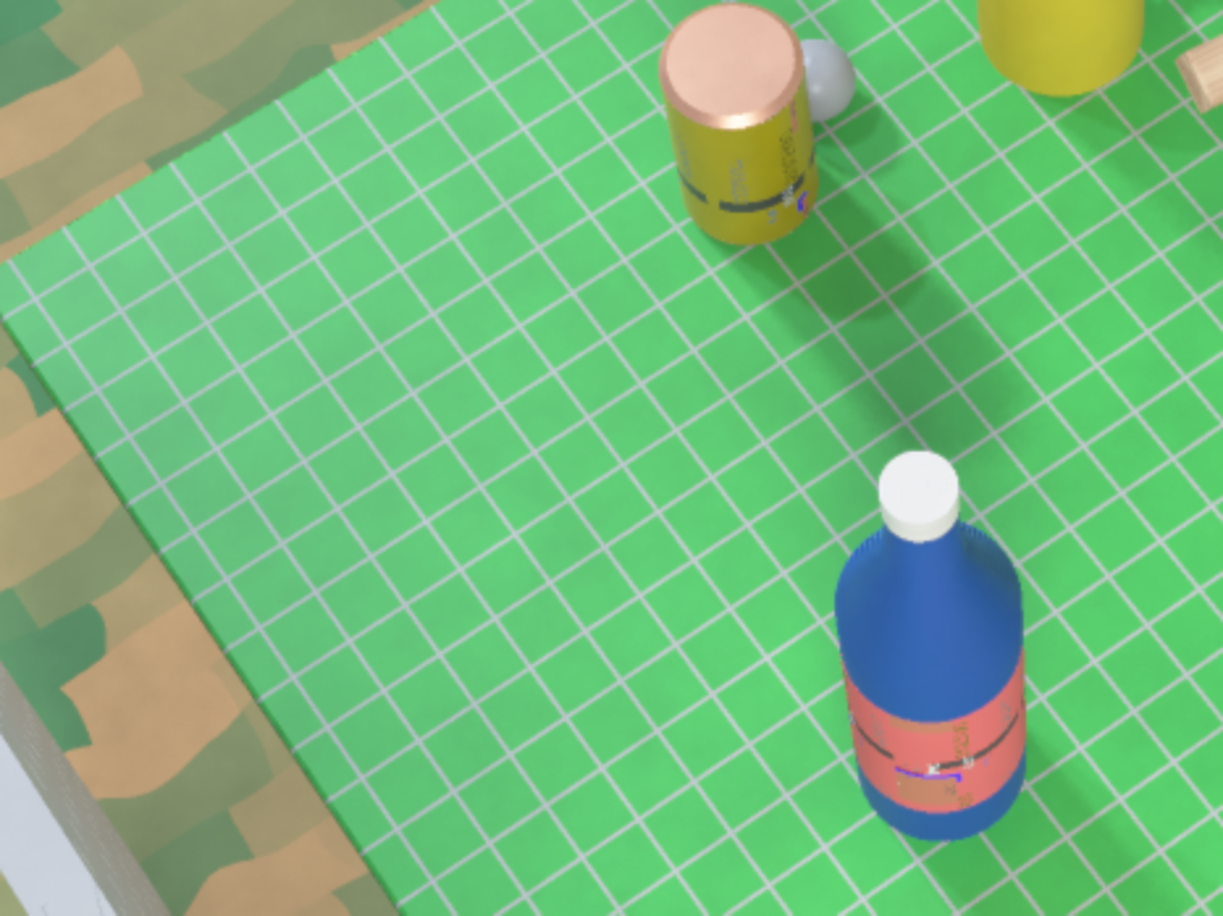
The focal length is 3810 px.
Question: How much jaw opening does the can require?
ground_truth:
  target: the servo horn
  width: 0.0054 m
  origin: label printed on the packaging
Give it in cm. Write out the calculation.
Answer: Distance from the camera ≈ 173.5 cm
Edges: (670, 133), (810, 113)
Apparent size = sqrt((810 - 670)^2 + (133 - 113)^2) = 141 px
True size = distance from the camera * apparent size / focal length = 173.5 * 141 / 3810 = 6.4 cm
